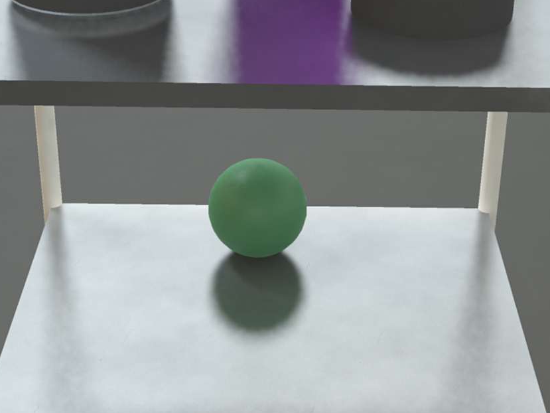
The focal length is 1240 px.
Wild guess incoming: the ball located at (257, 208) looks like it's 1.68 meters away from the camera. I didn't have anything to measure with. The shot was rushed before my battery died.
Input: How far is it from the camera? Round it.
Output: 0.68 meters
